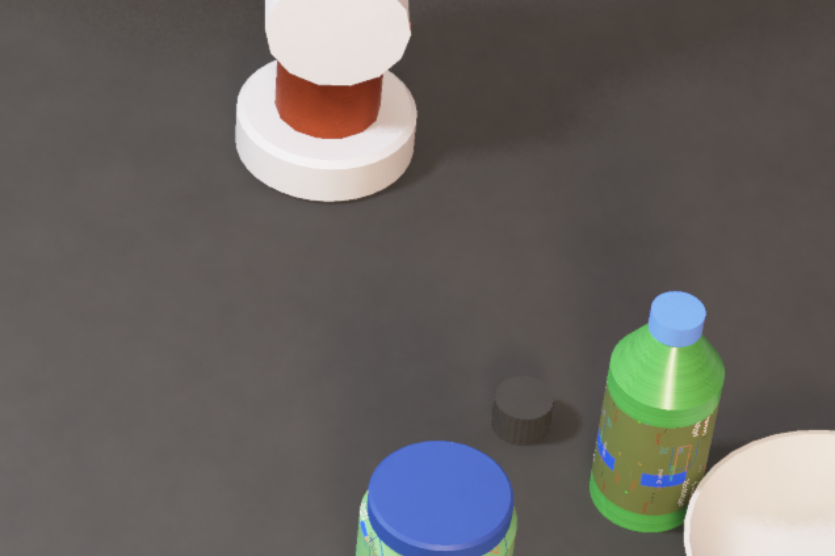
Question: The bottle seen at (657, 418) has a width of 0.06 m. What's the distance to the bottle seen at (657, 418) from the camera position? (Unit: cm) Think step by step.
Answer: Actual size = 6.0 cm (given)
Opposite edges: (604, 400), (714, 422)
Size in the image = sqrt((714 - 604)^2 + (422 - 400)^2) = 112 px
Focal length: about 2900 px
Distance from the camera = focal length * actual size / size in the image = 2900 * 6.0 / 112 = 155.4 cm
